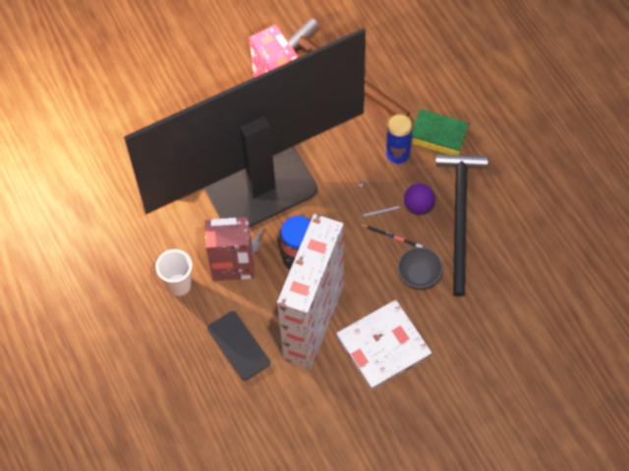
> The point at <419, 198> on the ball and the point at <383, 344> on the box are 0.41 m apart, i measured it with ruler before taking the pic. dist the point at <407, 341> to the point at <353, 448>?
About 0.31 m
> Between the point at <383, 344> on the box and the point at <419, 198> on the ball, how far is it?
0.41 m
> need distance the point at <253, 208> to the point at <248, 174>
About 0.12 m
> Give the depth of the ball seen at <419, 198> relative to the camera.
About 3.85 m
